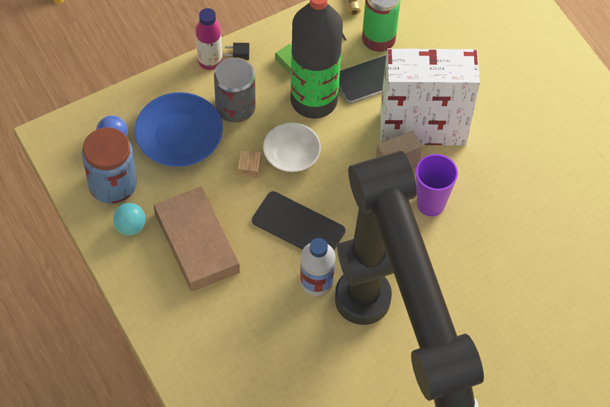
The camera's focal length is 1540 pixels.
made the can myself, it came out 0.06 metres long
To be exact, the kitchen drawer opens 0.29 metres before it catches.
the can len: 0.06 metres.
